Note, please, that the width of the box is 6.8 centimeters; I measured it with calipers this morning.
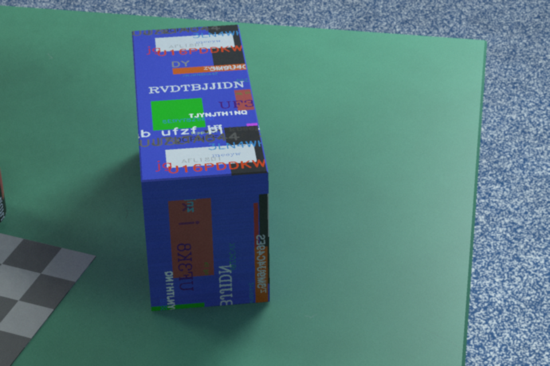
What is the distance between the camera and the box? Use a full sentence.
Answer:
Relative to the camera, the box sits at a depth of 71.4 centimeters.
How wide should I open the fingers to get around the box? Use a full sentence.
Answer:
The width of the box is 6.8 centimeters.
